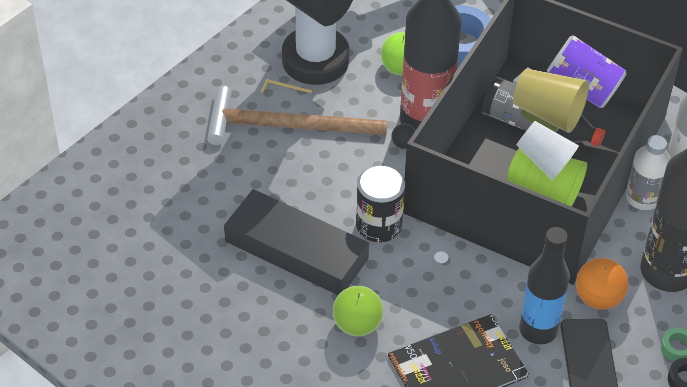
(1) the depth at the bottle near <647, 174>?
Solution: ~253 centimetres
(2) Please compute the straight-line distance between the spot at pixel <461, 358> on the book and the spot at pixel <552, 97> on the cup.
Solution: ~44 centimetres
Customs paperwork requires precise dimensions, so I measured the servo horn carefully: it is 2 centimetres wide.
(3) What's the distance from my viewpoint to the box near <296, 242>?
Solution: ~249 centimetres
